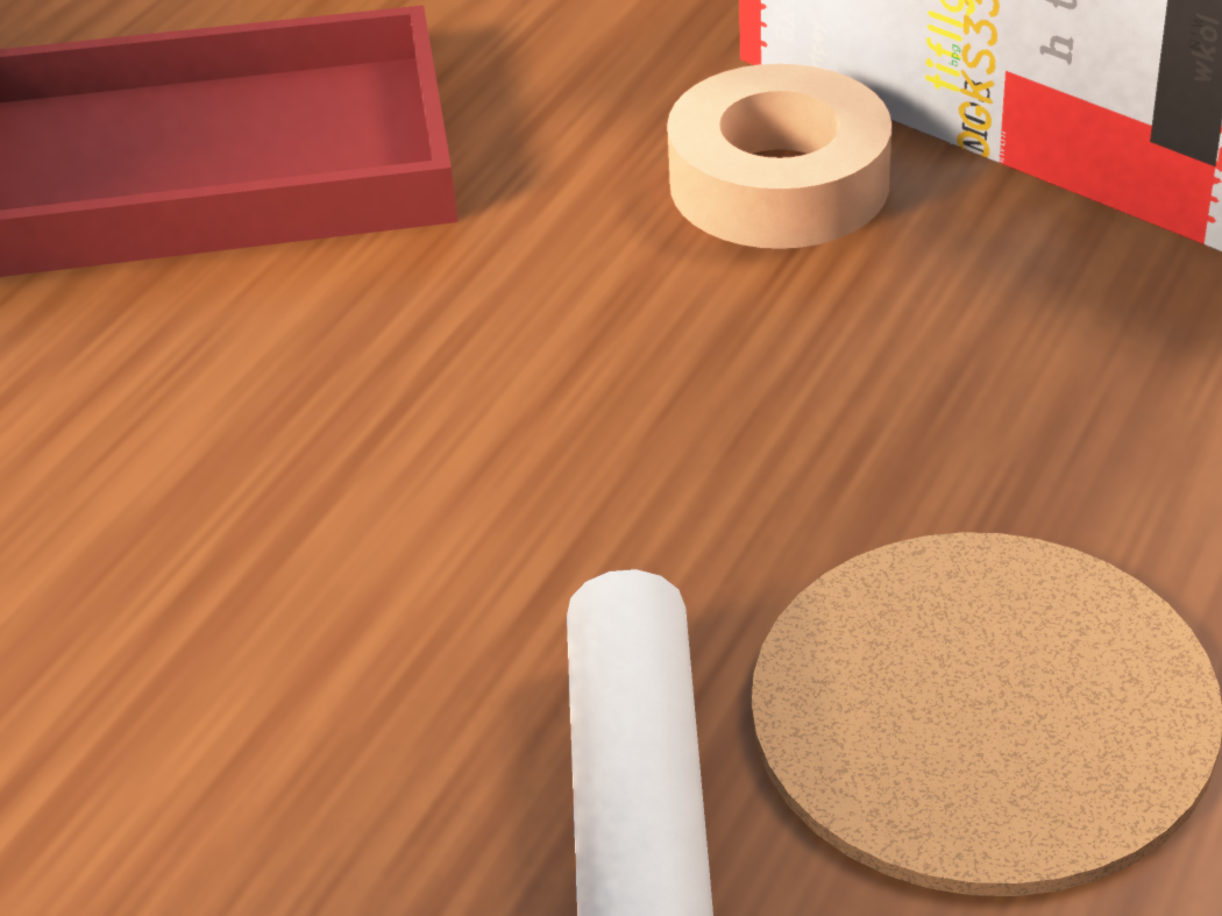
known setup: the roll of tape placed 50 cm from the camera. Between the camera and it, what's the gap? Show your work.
Depth = 50.0 cm (your figure)
Answer: 50.0 cm
